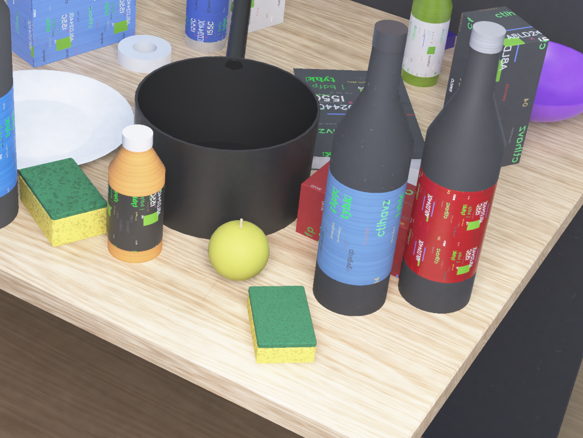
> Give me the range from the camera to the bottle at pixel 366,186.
111.6 cm
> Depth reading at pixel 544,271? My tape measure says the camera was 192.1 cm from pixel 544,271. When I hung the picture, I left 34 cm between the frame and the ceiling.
192.1 cm
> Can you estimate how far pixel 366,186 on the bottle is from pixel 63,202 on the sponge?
33.2 cm
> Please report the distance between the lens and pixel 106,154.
136.8 cm
